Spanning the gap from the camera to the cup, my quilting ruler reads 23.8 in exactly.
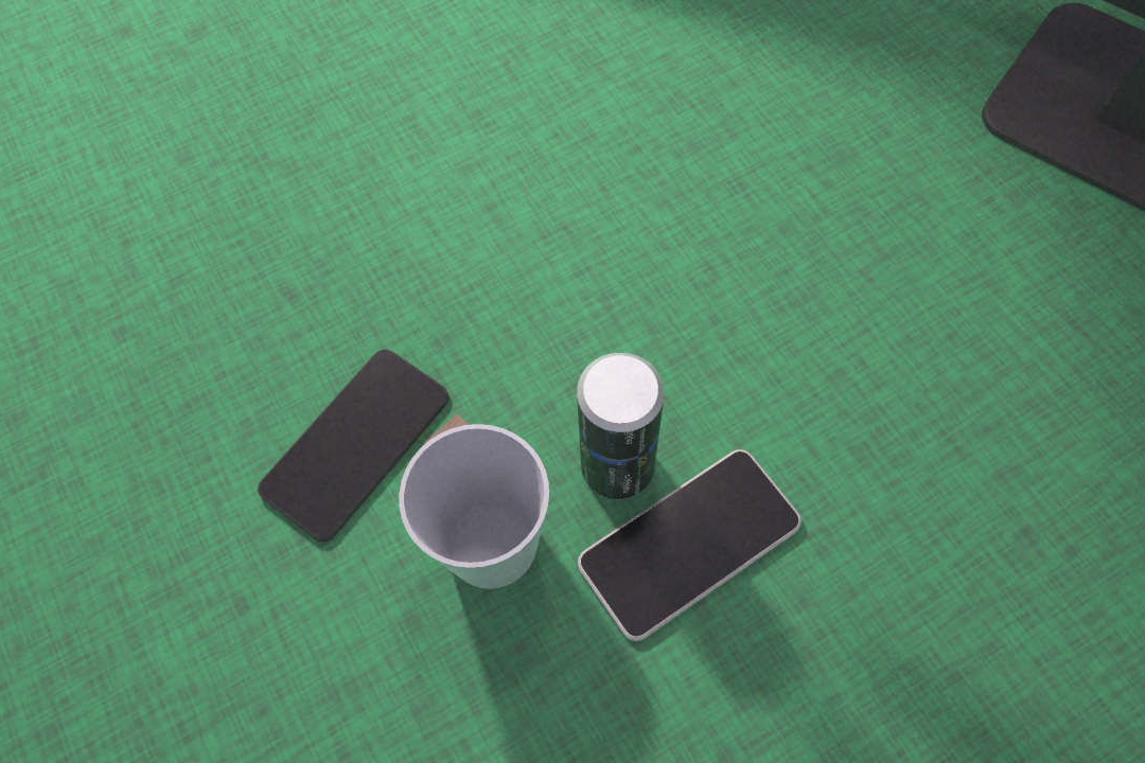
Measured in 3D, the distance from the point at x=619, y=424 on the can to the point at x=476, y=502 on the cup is 5.3 in.
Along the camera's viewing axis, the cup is 23.8 in out.
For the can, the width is 1.6 in.
